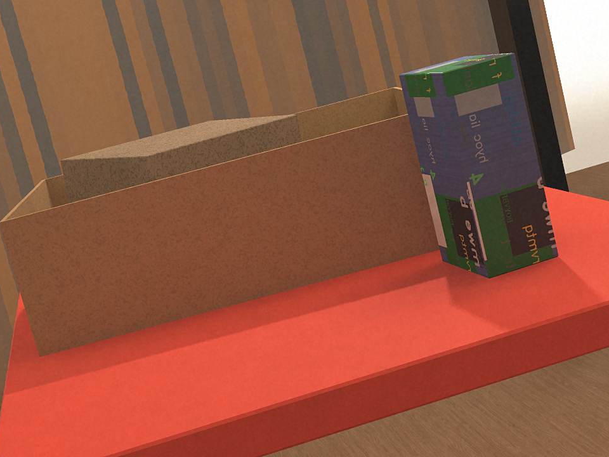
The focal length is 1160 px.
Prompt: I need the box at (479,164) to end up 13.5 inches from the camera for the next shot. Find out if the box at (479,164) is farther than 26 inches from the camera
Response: Yes

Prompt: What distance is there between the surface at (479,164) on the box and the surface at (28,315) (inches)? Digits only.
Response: 15.7

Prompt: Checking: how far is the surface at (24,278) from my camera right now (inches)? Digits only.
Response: 38.3

